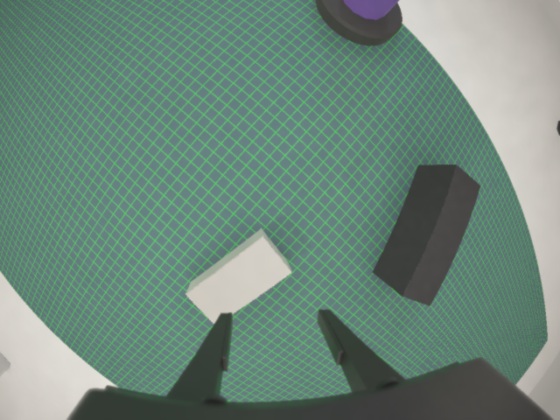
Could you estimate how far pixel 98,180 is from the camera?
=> 19.4 cm
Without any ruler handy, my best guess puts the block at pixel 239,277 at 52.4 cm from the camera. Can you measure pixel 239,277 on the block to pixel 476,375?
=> 17.9 cm
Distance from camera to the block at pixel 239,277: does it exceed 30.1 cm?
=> No
